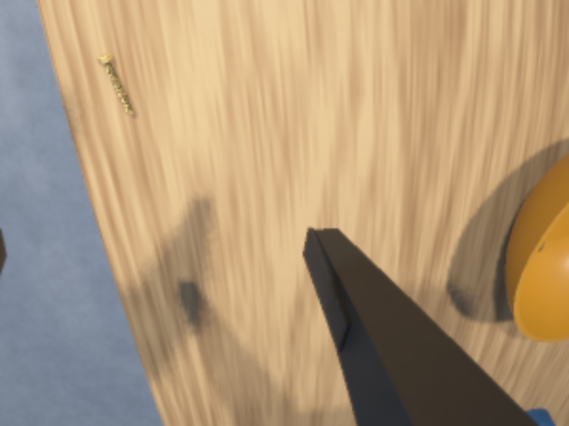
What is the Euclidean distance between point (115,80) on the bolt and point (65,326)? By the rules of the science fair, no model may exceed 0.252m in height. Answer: 1.564m
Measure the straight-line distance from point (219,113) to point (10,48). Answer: 1.062m
